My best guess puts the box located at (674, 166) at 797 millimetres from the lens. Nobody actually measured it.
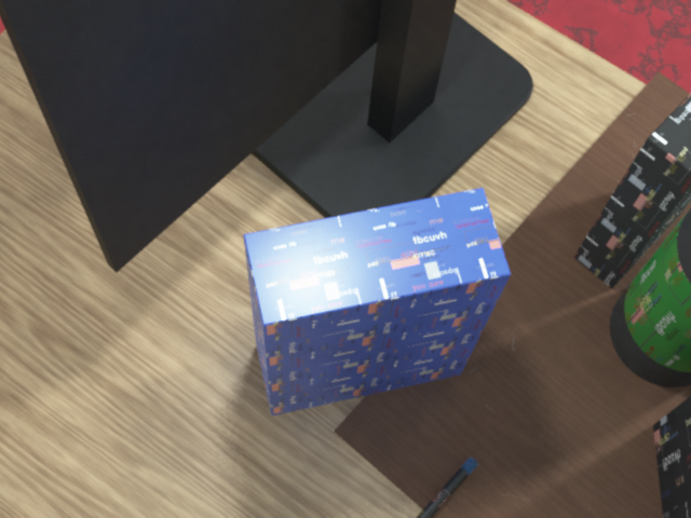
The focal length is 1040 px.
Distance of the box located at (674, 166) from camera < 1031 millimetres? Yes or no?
yes
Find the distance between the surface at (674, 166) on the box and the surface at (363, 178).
267 millimetres
